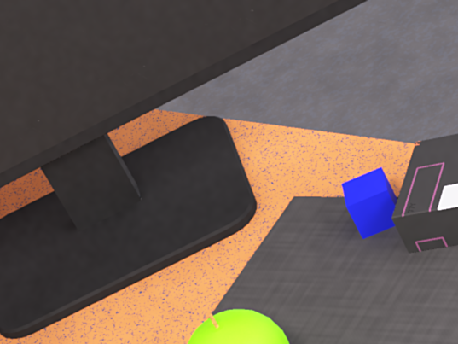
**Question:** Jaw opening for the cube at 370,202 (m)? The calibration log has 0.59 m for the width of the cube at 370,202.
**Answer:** Roughly 0.03 m. The 0.59 m figure must have the wrong number or unit.

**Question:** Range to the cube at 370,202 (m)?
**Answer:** Approximately 1.46 m.

